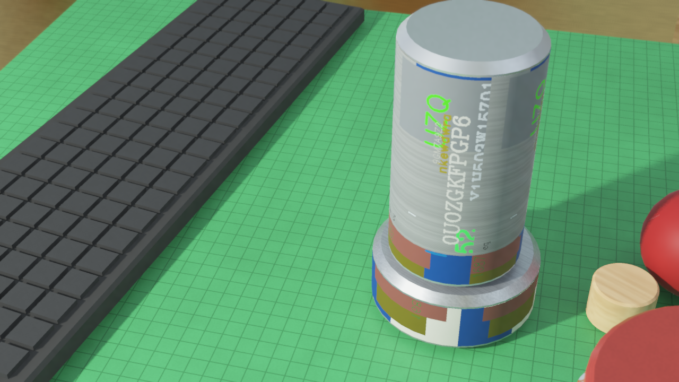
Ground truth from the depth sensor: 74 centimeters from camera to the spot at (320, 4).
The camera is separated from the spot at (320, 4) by 74 centimeters.
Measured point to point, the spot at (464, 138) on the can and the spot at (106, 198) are 23.8 centimeters apart.
